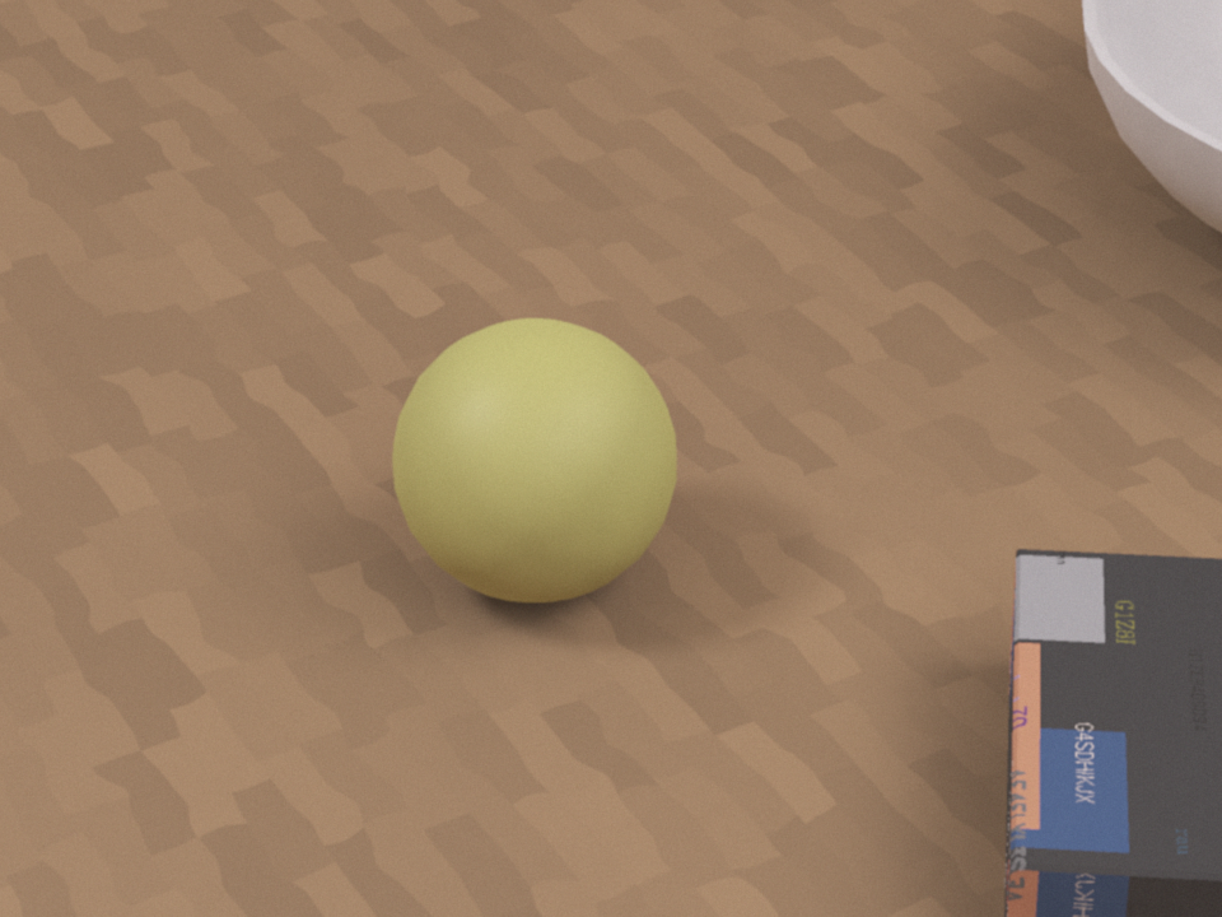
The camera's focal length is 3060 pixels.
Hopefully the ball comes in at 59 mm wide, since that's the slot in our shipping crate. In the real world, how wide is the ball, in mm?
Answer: 55
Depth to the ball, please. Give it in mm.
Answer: 583
